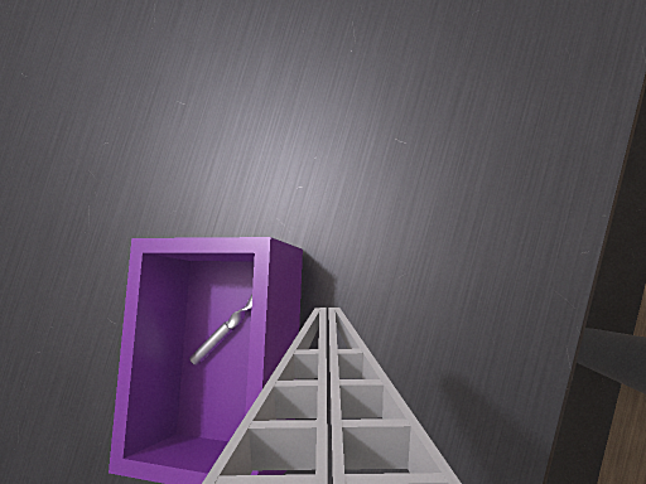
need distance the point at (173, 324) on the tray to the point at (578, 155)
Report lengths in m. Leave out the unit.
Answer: 0.235
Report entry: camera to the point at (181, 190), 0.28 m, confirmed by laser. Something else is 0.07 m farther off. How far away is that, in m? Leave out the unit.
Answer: 0.35
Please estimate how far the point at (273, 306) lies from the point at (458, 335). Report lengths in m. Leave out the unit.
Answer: 0.095
